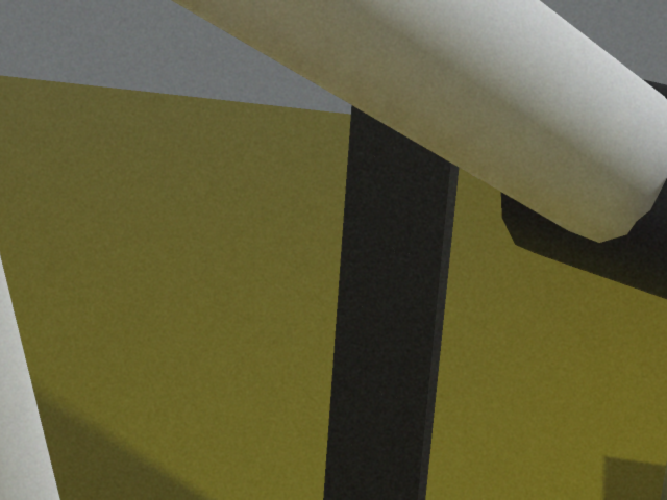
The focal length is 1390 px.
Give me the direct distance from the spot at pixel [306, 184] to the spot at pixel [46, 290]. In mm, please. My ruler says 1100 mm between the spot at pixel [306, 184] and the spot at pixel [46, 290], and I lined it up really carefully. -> 1100 mm
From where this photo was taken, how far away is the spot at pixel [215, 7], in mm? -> 350 mm
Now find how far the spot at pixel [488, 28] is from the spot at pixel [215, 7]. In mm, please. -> 84 mm
